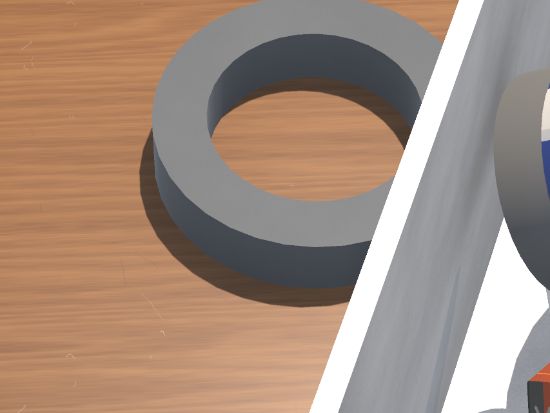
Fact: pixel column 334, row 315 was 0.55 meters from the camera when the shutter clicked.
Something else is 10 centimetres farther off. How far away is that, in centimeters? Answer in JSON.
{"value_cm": 65}
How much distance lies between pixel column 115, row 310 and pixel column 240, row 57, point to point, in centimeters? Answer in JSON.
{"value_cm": 7.9}
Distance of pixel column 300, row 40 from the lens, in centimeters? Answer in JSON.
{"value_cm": 58.5}
